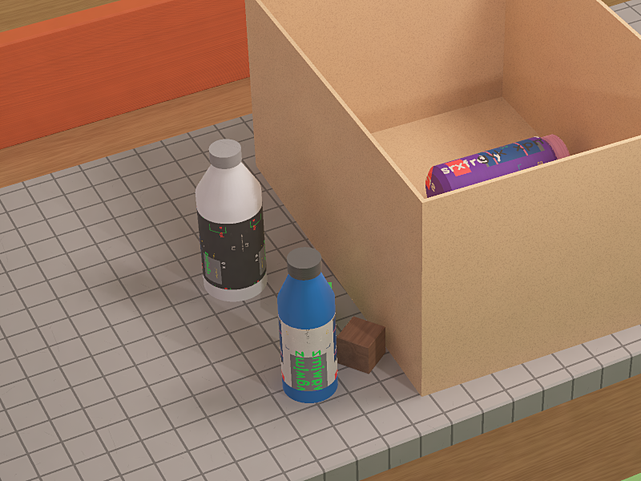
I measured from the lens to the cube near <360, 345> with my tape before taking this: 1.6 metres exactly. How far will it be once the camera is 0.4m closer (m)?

That comes to 1.2m.

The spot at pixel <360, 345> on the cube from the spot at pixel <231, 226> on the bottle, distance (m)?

I get 0.17m.

